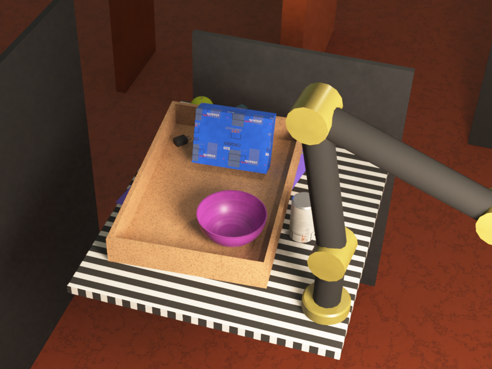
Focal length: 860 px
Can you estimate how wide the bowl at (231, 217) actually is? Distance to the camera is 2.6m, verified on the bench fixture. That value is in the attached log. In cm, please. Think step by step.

Depth = 260.0 cm (your figure)
Edge pixels: (197, 218), (266, 218)
Apparent span = 266 - 197 = 69 px
Real span = depth · apparent span / focal length = 260.0 · 69 / 860 = 20.9 cm
